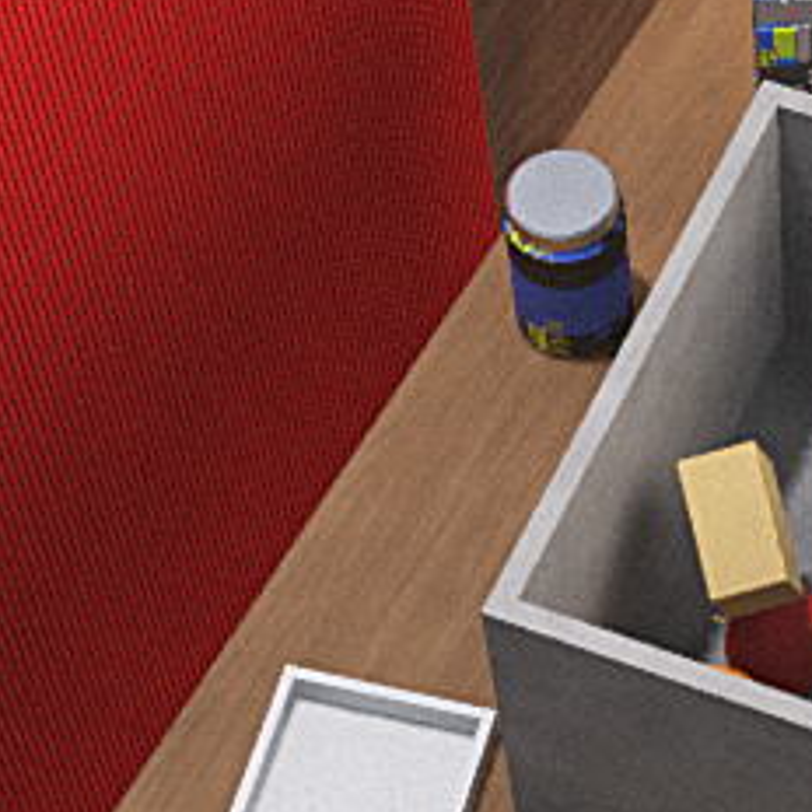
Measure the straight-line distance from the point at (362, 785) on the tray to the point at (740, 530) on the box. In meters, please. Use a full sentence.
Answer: The Euclidean distance from the point at (362, 785) on the tray to the point at (740, 530) on the box measures 0.27m.
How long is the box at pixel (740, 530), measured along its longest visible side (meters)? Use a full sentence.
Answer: Along its longest axis, the box at pixel (740, 530) measures 0.09m.
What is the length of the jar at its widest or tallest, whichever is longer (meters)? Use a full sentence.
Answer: The span of the jar along its longest direction is 0.13m.
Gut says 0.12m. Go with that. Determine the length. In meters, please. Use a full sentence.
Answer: Along its longest axis, the jar measures 0.13m.
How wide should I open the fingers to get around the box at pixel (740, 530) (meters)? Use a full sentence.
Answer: The box at pixel (740, 530) measures 0.05m across.
